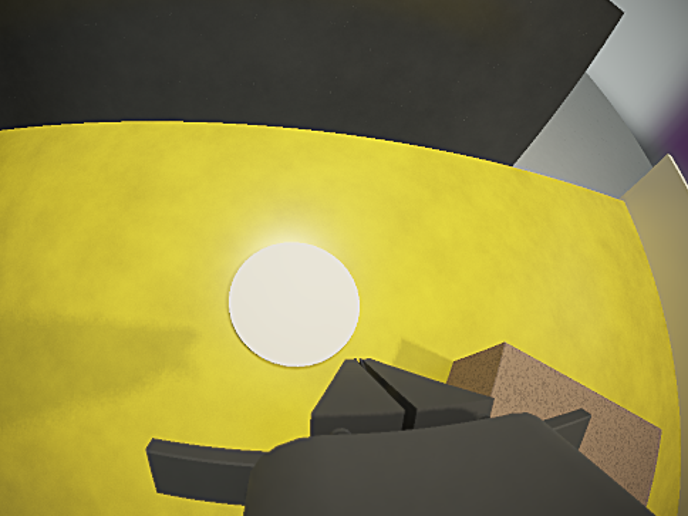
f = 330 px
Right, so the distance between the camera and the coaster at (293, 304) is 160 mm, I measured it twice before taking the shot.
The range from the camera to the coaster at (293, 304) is 160 mm.
